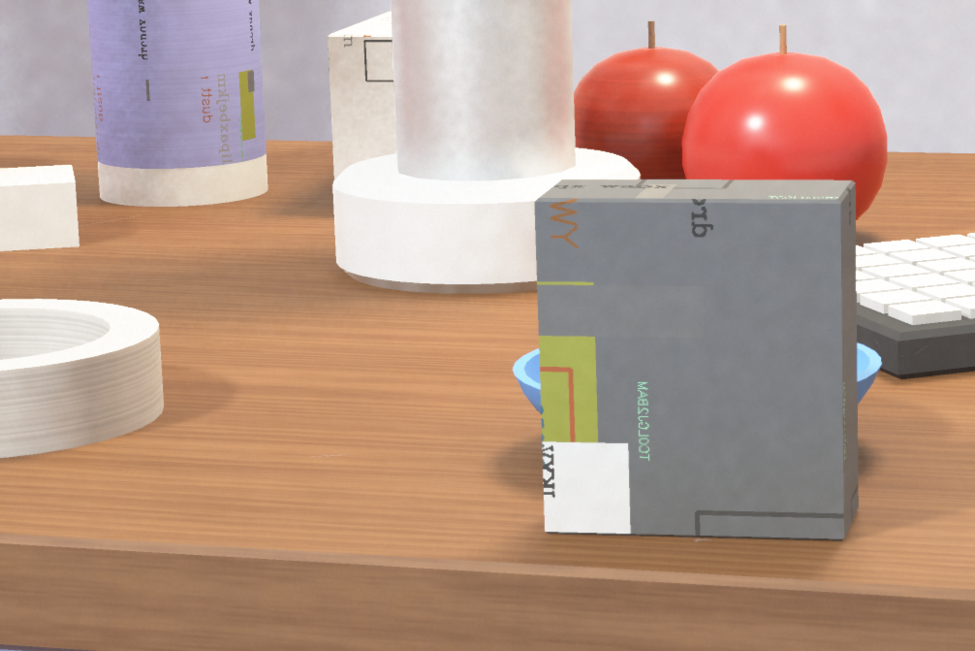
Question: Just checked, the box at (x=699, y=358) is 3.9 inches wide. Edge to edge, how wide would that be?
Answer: 3.9 inches

